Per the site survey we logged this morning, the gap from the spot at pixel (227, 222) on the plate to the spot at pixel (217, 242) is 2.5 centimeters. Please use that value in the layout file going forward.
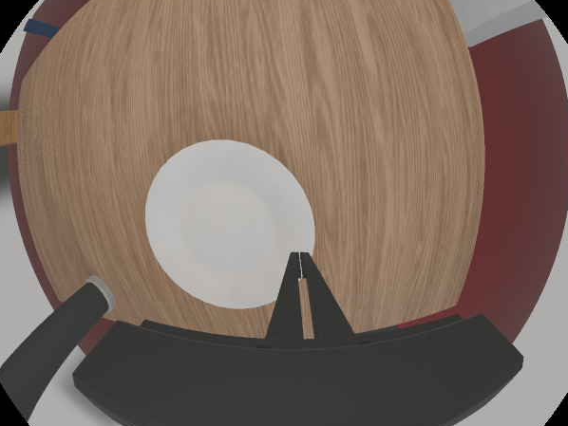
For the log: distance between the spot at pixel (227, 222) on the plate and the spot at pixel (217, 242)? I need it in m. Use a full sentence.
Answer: The straight-line distance between the spot at pixel (227, 222) on the plate and the spot at pixel (217, 242) is 0.025 meters.
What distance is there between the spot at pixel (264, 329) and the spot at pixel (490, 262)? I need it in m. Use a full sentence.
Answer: Measured in 3D, the distance from the spot at pixel (264, 329) to the spot at pixel (490, 262) is 1.575 meters.
